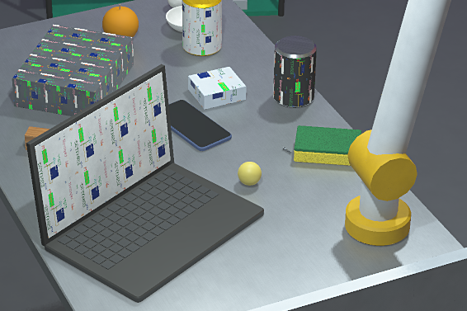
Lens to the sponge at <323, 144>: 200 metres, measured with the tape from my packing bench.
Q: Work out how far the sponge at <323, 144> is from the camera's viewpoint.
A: Roughly 2.8 metres. The 200 metres figure must have the wrong number or unit.
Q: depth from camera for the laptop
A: 2.71 metres.
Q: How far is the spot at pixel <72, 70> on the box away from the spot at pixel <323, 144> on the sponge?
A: 0.48 metres.
